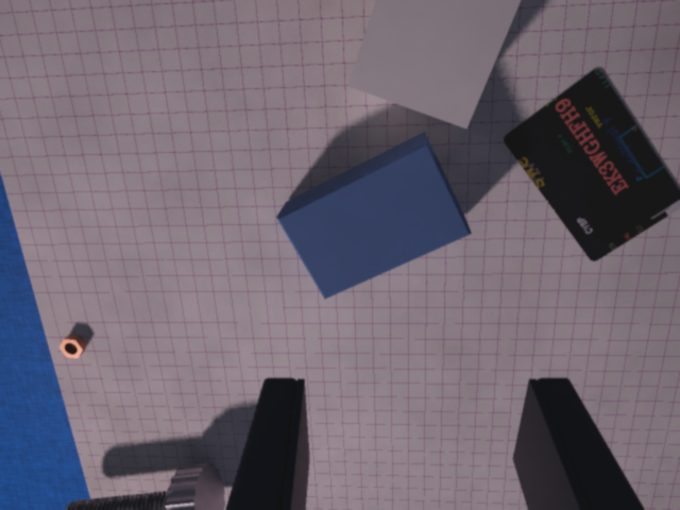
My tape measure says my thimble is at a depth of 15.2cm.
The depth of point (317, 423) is 35.6cm.
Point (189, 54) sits 27.8cm from the camera.
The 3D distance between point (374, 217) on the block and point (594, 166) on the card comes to 11.5cm.
